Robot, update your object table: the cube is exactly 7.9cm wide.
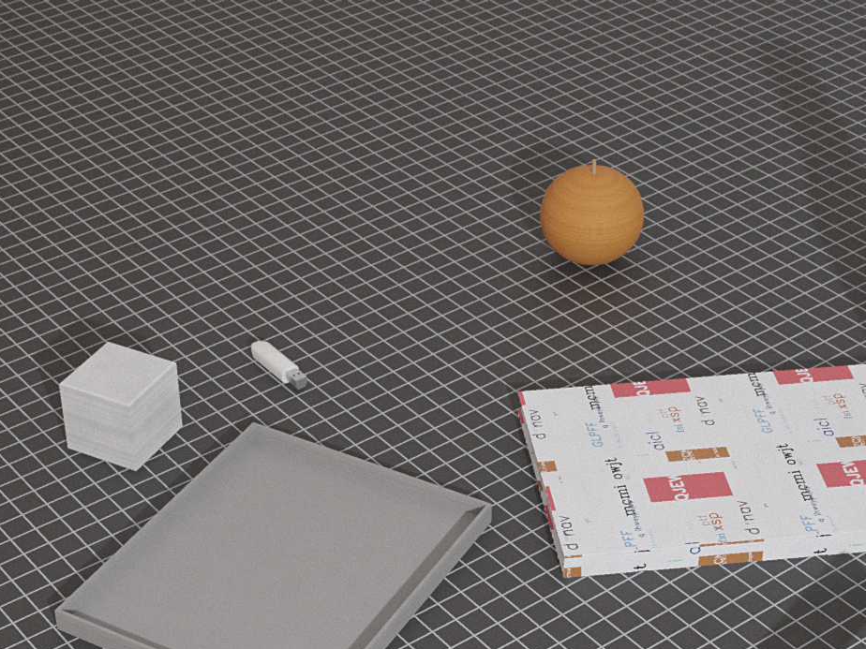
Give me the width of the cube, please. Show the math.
True size = 7.9 cm (from the question)
So the width is 7.9 cm.
